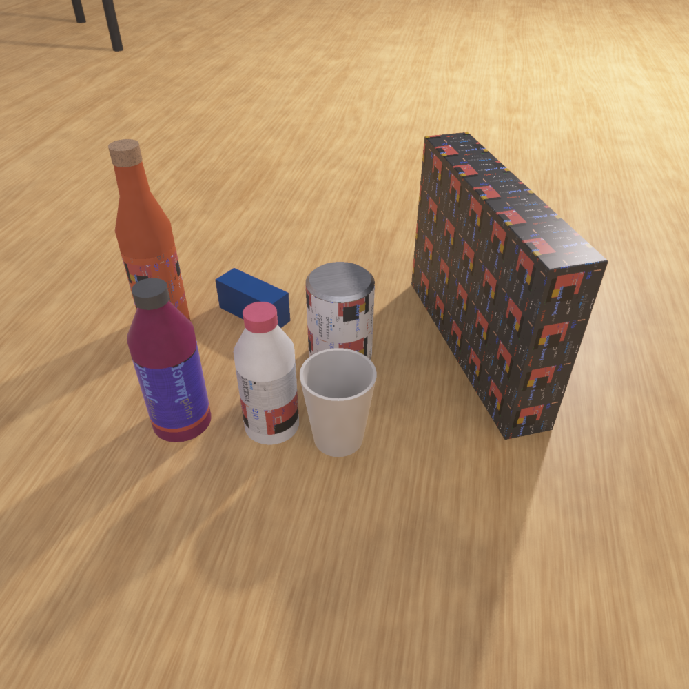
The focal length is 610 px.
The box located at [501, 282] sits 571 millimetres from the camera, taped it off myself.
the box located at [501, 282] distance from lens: 571 millimetres
